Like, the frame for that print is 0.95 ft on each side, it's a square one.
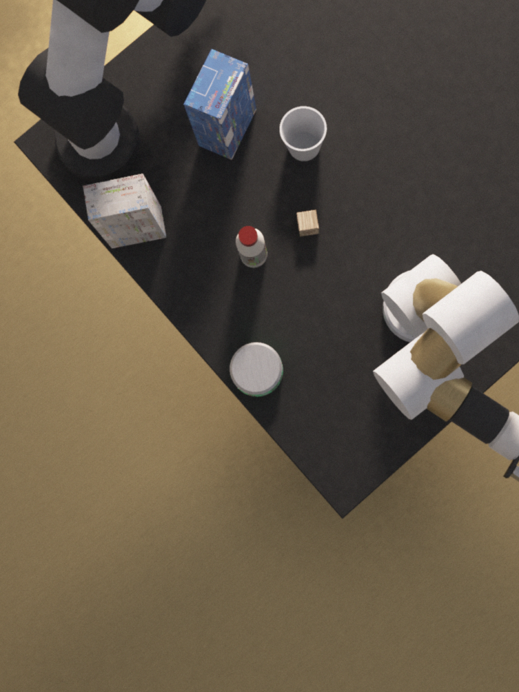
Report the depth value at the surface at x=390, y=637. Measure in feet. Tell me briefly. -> The surface at x=390, y=637 has a depth from the camera of 7.7 ft.
